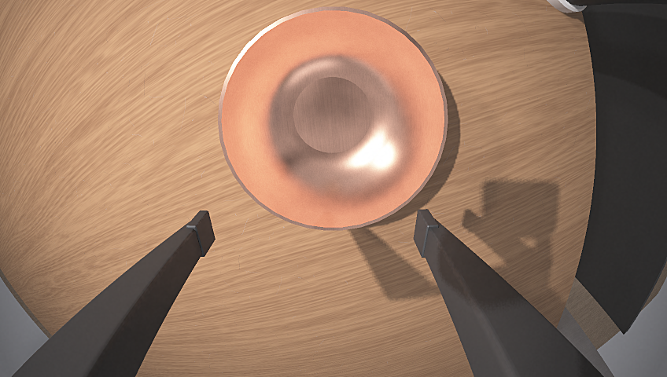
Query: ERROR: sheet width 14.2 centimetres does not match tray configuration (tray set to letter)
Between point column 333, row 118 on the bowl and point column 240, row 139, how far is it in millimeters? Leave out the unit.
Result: 83
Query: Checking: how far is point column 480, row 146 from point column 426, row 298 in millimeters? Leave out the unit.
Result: 215
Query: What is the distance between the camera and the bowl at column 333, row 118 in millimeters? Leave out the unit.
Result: 234
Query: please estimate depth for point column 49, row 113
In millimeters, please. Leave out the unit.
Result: 211
